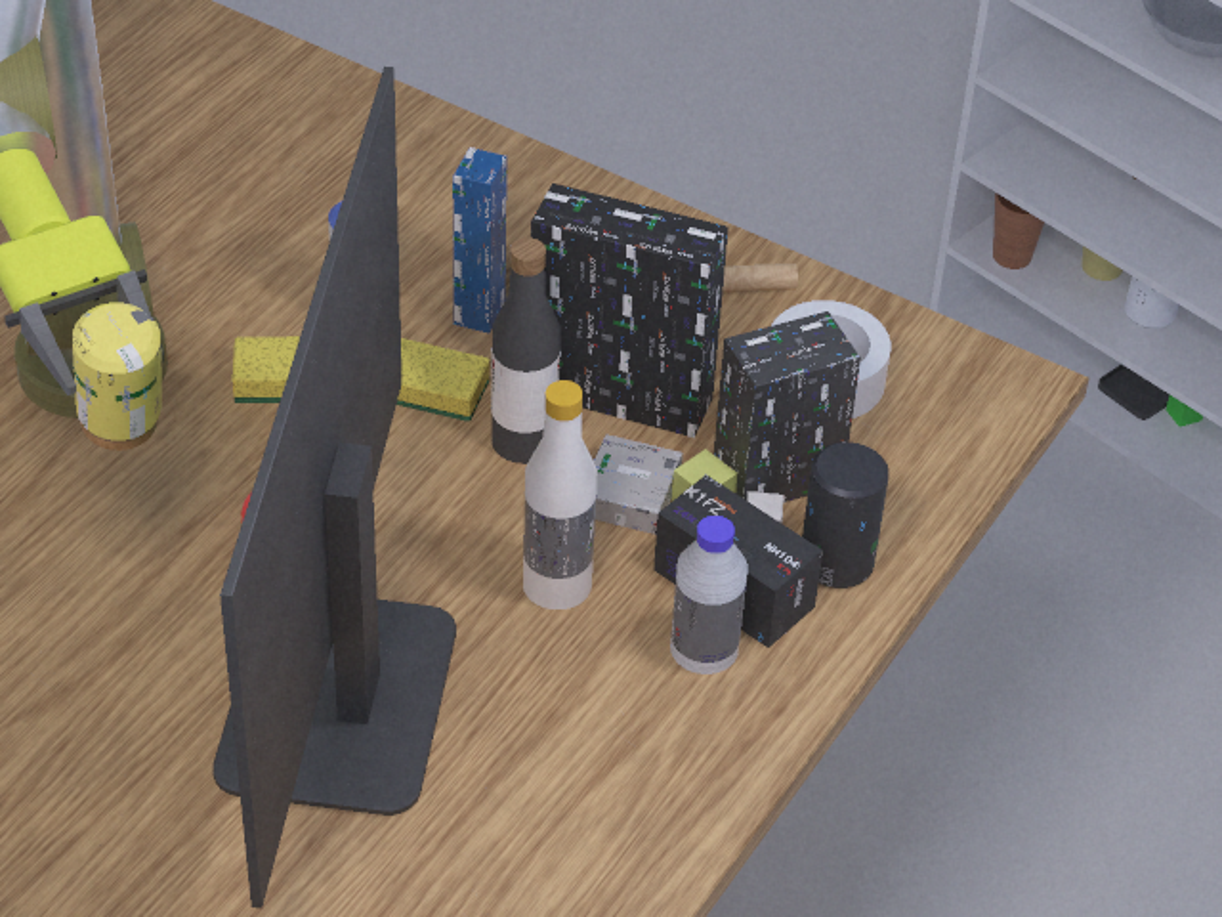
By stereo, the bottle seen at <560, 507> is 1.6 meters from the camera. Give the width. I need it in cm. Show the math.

Depth = 160.0 cm (your figure)
Edges: (526, 493), (595, 496)
Size in the image = sqrt((595 - 526)^2 + (496 - 493)^2) = 69 px
Focal length: about 2670 px
Physical size = depth * size in the image / focal length = 160.0 * 69 / 2670 = 4.1 cm
